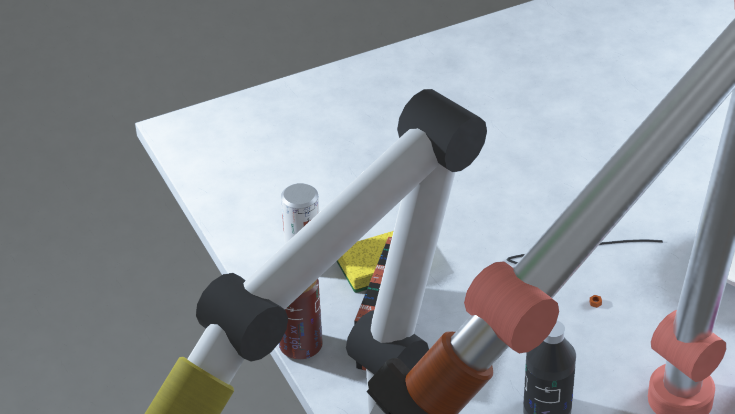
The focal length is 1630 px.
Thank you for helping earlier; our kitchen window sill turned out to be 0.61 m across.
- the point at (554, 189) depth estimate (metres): 2.48
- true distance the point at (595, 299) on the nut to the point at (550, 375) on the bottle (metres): 0.27
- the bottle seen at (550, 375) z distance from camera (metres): 2.06
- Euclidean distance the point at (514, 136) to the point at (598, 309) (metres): 0.4
